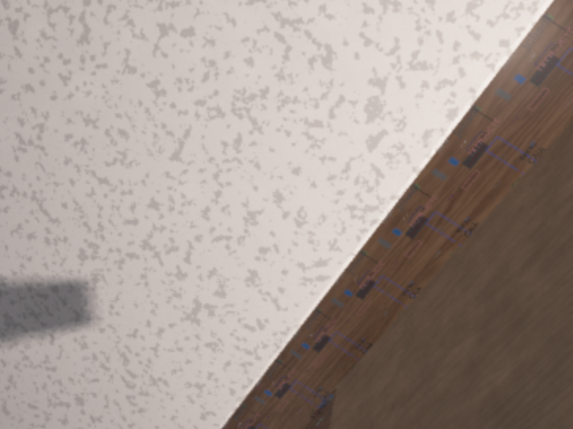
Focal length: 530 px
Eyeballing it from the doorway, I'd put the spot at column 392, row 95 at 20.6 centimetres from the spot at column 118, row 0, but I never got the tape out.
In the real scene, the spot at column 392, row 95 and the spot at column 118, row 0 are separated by 11.6 centimetres, point to point.
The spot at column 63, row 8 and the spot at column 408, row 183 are 16.1 centimetres apart.
